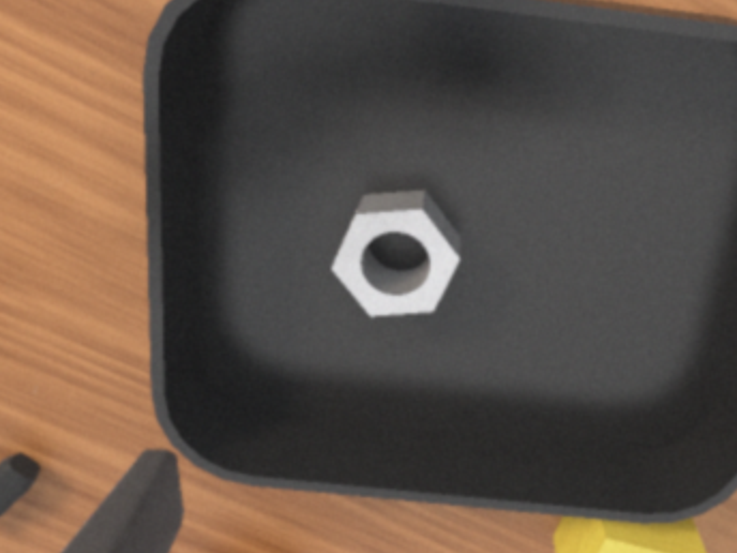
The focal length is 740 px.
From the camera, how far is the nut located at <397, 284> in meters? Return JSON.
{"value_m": 0.27}
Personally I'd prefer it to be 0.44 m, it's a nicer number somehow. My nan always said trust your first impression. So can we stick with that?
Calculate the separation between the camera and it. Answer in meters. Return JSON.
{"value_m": 0.27}
